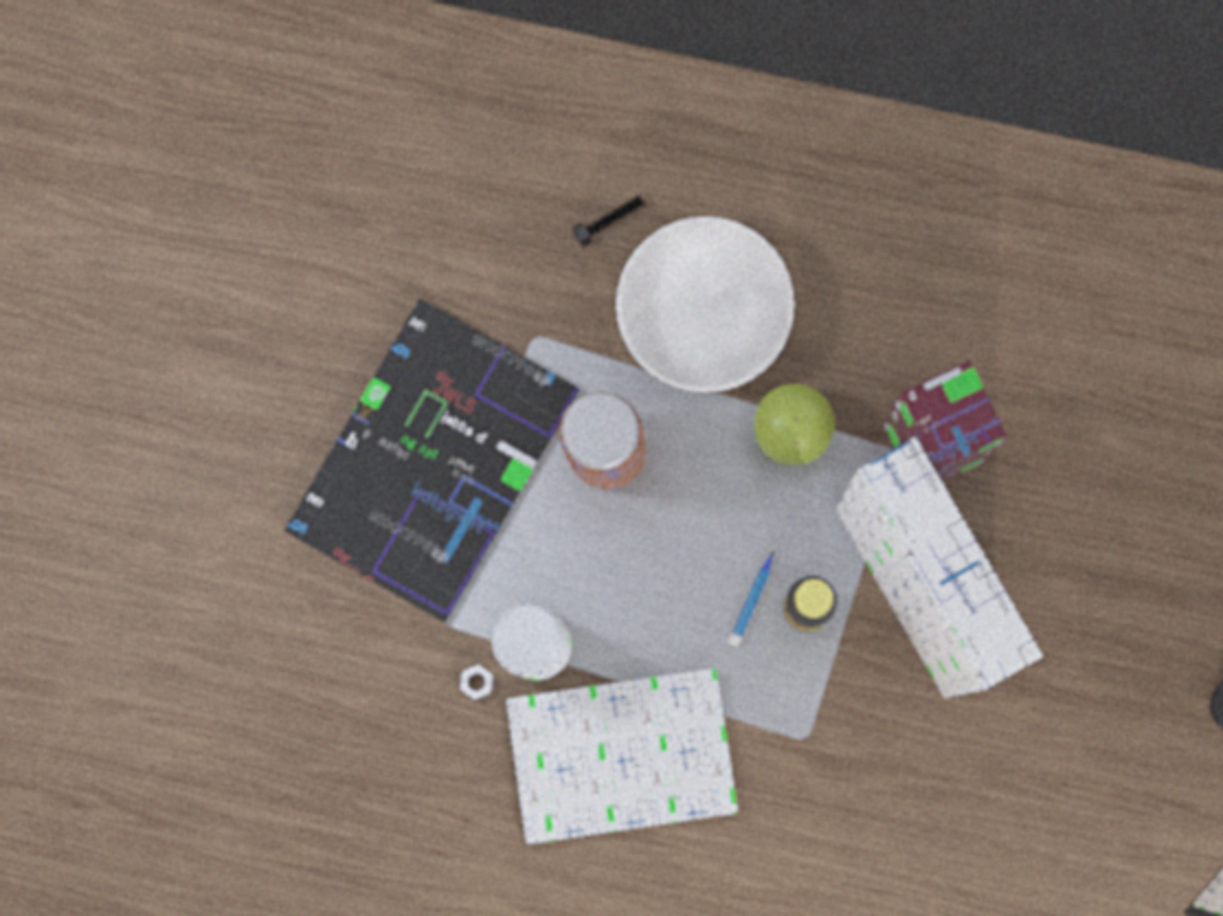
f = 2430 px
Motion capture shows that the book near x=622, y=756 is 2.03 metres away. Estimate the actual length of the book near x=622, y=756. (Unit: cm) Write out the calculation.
Distance = 203.0 cm, as given
Endpoints: (518, 771), (725, 740)
Apparent size = sqrt((725 - 518)^2 + (771 - 740)^2) = 209 px
Physical size = distance * apparent size / focal length = 203.0 * 209 / 2430 = 17.5 cm
